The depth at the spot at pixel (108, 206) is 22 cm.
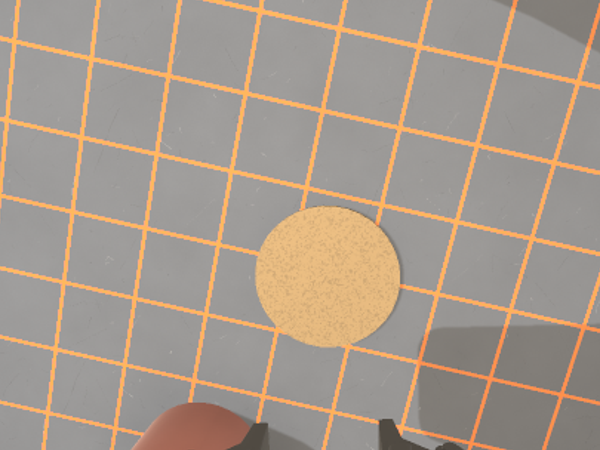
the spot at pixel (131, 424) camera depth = 23 cm.
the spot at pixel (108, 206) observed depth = 22 cm.
